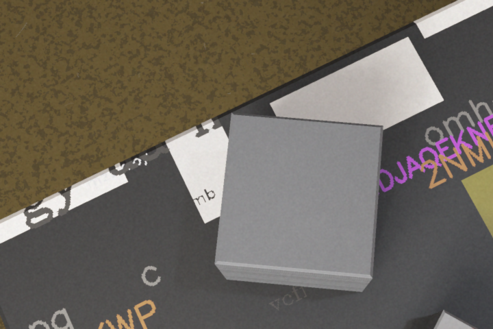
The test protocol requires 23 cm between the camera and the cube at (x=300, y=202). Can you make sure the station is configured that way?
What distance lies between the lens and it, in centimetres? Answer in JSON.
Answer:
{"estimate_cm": 28}
